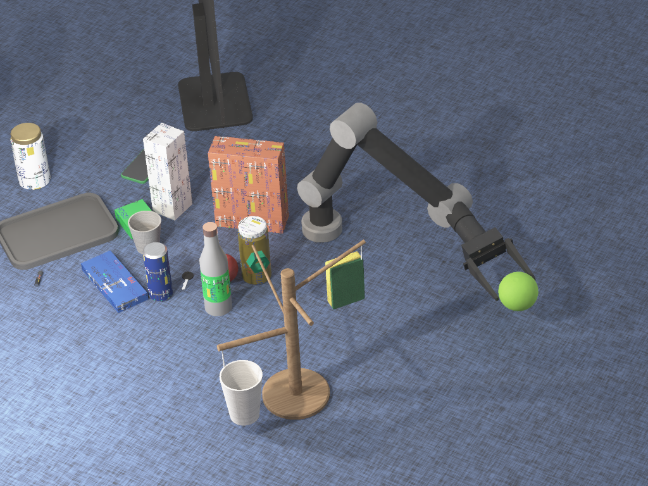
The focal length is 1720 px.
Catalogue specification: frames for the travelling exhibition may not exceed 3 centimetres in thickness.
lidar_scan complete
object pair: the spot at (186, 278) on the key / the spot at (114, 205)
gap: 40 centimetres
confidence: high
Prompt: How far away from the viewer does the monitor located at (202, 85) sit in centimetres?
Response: 528 centimetres

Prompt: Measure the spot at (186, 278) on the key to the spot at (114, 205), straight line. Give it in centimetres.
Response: 40 centimetres

